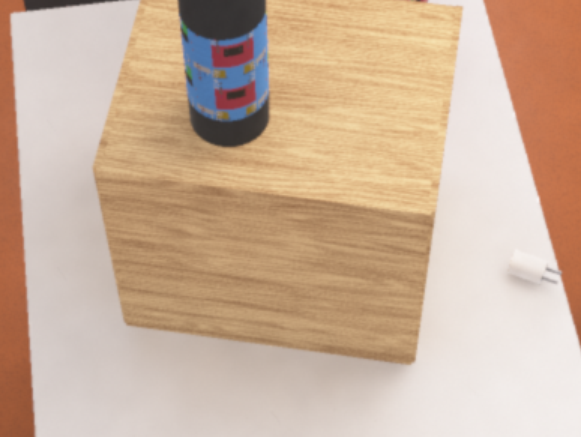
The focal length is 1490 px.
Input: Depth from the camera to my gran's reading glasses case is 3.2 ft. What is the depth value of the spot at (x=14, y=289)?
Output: 9 ft
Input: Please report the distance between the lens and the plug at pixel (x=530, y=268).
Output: 5.3 ft
